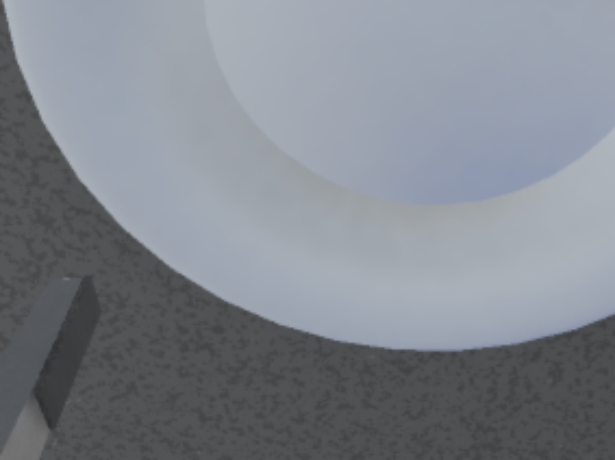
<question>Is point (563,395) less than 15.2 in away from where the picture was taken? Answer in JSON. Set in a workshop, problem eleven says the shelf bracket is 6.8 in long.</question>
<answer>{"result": true}</answer>
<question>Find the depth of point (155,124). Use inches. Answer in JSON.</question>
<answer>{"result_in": 10.1}</answer>
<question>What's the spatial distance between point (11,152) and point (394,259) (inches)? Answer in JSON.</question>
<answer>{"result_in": 4.6}</answer>
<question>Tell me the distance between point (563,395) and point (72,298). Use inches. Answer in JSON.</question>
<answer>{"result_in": 8.7}</answer>
